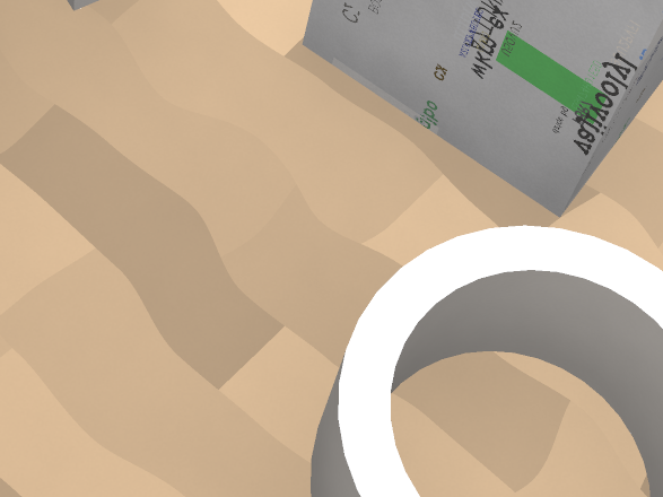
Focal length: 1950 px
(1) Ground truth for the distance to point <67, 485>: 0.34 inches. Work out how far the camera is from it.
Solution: About 19 inches, going by the photo. Is 0.34 inches a typo?
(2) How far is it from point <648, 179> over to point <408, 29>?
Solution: 3.4 inches
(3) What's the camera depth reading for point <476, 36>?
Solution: 19.6 inches
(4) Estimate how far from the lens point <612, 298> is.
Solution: 18.7 inches
